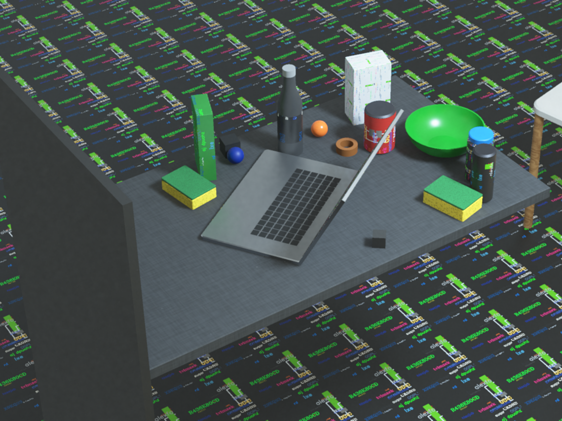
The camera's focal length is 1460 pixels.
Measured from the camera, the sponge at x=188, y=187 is 3.32 metres away.
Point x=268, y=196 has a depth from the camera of 3.32 metres.
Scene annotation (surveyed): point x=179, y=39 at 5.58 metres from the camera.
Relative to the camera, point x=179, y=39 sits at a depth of 5.58 metres.
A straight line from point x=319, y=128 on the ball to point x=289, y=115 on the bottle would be 0.13 metres long.
